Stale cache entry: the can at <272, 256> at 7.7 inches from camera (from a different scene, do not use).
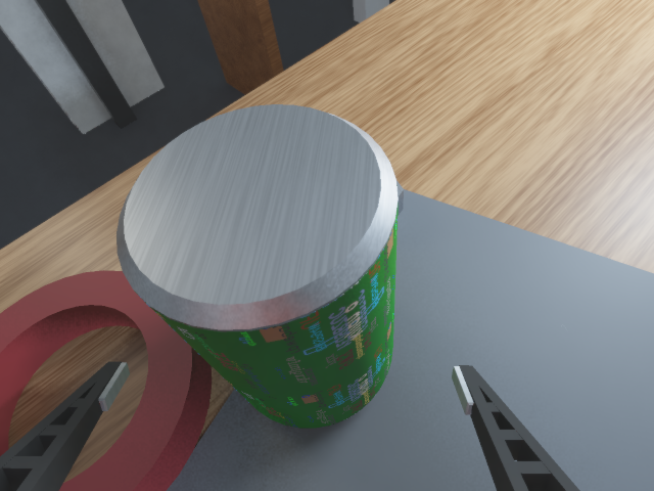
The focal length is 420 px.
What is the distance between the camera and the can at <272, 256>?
3.7 inches.
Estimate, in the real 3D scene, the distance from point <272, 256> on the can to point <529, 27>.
Straight line: 13 inches.
